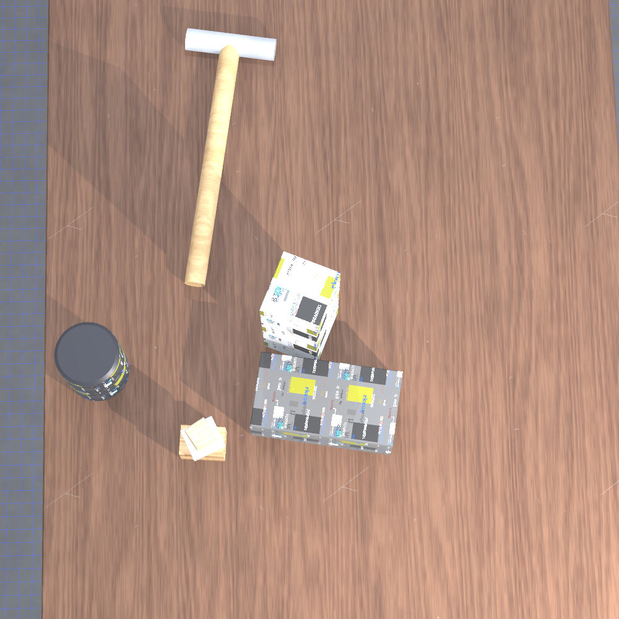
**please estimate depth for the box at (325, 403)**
192 centimeters

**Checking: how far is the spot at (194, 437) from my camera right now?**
188 centimeters

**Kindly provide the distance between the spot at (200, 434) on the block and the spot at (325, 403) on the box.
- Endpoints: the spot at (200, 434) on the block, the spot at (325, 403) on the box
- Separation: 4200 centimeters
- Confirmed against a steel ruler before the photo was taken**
I think there's been a mix-up: it looks like 15 centimeters, not 4200 centimeters.

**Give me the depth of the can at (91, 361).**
189 centimeters

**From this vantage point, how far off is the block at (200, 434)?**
188 centimeters

